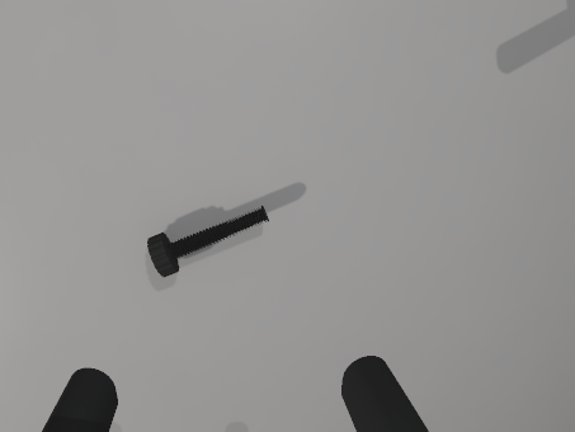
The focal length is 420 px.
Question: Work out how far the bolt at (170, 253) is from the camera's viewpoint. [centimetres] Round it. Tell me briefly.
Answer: Close to 22 cm.

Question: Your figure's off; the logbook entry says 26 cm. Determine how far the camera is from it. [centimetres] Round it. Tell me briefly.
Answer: 26 cm.

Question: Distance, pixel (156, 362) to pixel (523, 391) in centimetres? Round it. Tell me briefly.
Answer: 38 cm

